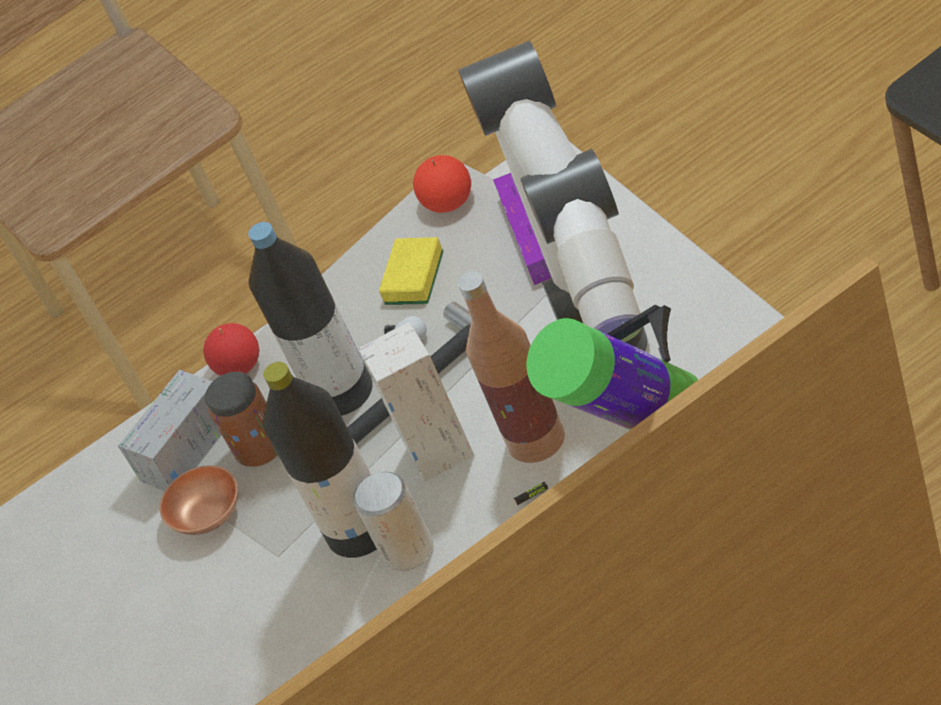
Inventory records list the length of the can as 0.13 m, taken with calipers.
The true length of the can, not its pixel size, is 0.13 m.
